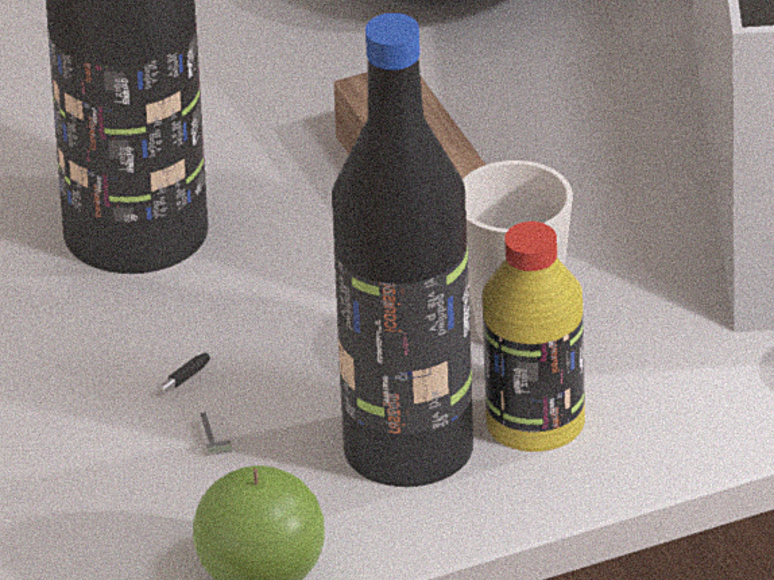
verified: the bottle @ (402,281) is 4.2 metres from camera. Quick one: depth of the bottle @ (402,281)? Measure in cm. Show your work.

Depth = 420.0 cm (your figure)
No estimate is needed, so the answer is 420.0 cm.
